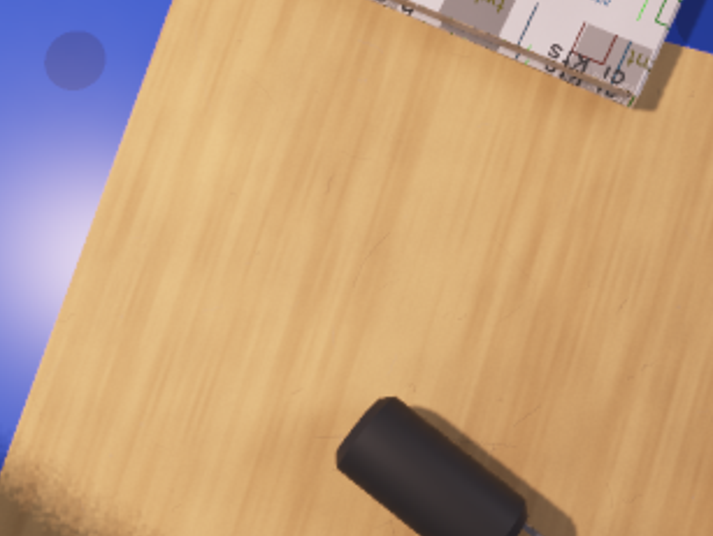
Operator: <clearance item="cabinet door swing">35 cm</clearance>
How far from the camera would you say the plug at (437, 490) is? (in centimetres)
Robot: Somewhere near 17.4 cm.
